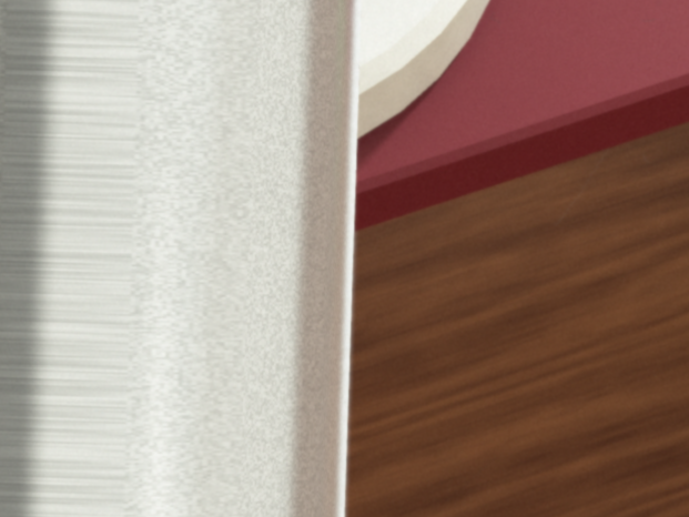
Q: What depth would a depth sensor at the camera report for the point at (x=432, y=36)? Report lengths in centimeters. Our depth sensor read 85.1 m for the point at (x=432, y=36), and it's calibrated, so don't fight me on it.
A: I think there's been a mix-up: it looks like 85.1 cm, not 85.1 m.
